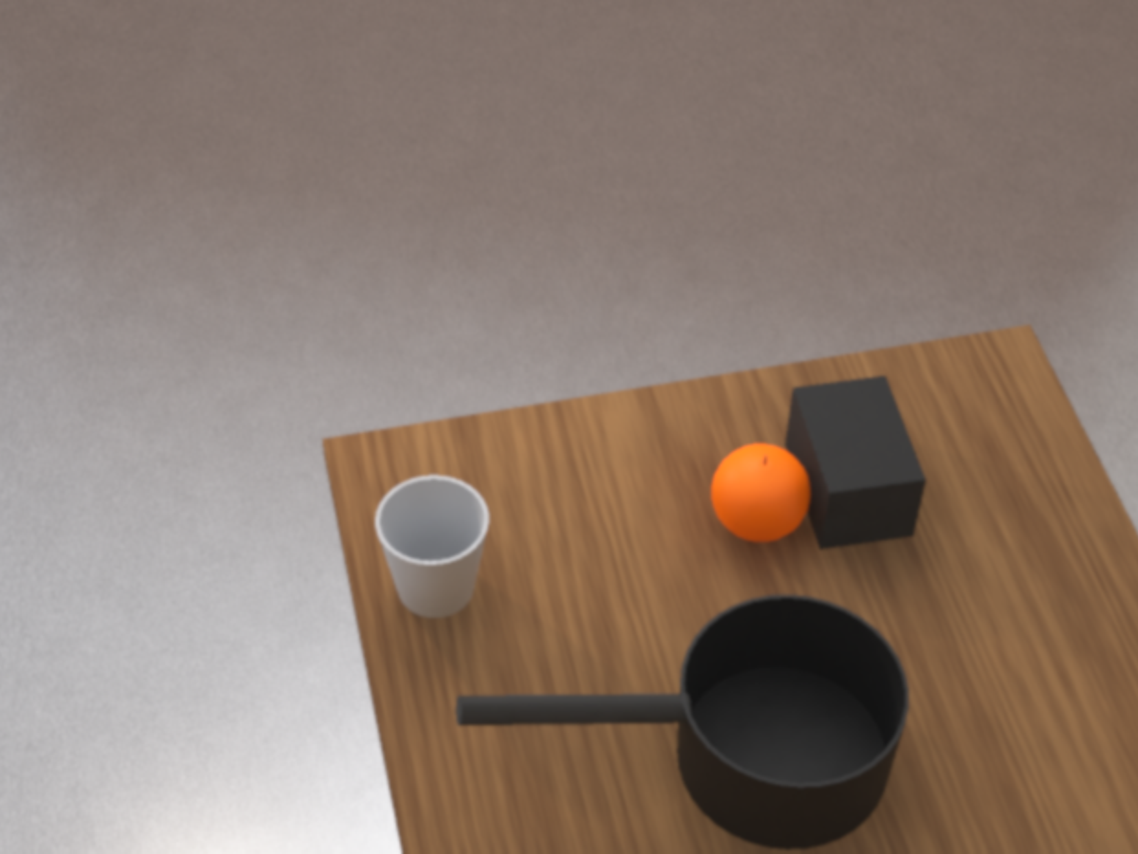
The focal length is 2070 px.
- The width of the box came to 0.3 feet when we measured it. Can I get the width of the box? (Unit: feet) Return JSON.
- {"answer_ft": 0.3}
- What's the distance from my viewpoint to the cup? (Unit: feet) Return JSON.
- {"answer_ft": 5.7}
